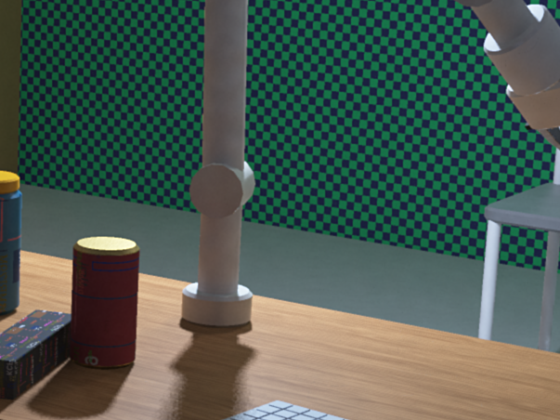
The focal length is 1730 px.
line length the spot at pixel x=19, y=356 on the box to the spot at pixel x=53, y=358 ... 0.3 feet
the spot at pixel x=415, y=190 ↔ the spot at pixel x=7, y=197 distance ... 11.5 feet
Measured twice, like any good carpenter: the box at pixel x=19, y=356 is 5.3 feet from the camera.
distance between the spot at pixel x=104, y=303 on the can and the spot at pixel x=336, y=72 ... 12.3 feet
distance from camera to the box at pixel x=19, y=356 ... 5.3 feet
